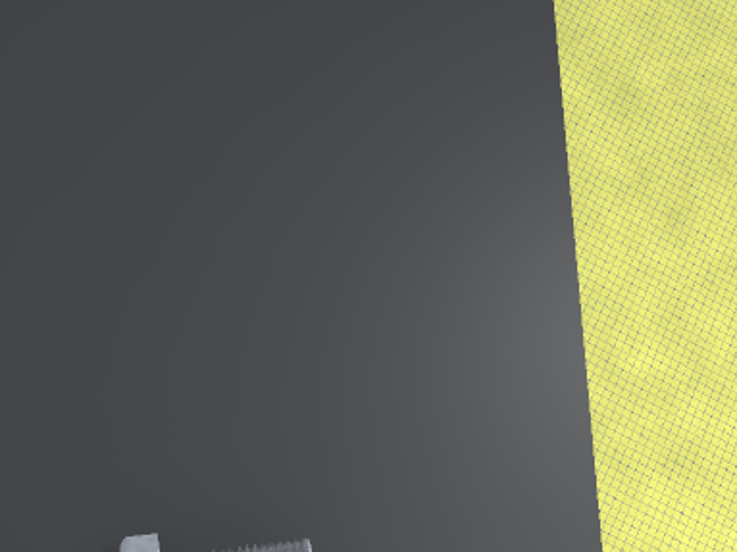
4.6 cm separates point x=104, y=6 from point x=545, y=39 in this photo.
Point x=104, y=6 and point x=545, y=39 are 4.6 cm apart.
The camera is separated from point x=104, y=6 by 10.3 cm.
